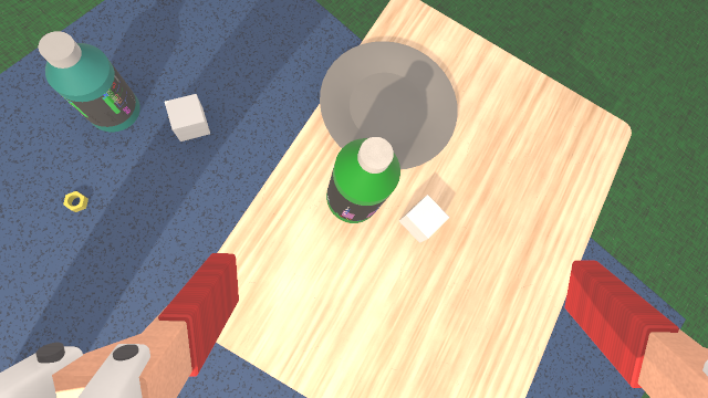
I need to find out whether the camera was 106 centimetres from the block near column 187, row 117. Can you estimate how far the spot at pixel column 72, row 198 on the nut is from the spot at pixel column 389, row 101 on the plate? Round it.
~39 centimetres

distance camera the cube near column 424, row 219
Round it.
~49 centimetres

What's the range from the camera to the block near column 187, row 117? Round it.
~48 centimetres

